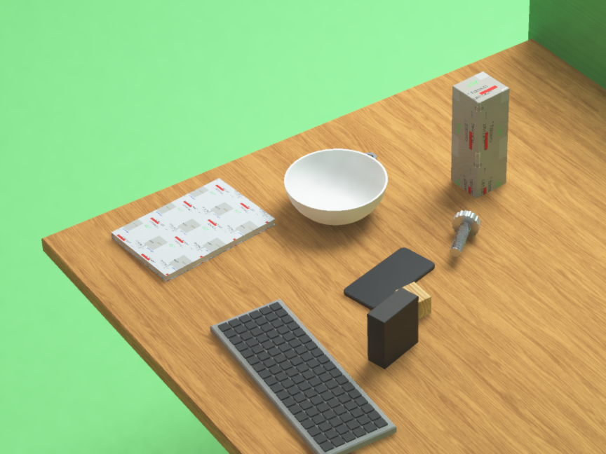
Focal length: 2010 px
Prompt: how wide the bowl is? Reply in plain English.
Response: The width across the bowl works out to 0.17 meters.

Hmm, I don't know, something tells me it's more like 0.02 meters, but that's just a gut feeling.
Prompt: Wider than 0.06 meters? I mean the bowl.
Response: yep

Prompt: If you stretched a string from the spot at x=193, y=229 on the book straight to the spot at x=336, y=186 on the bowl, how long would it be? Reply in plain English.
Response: Between the spot at x=193, y=229 on the book and the spot at x=336, y=186 on the bowl, the distance is 0.27 meters.

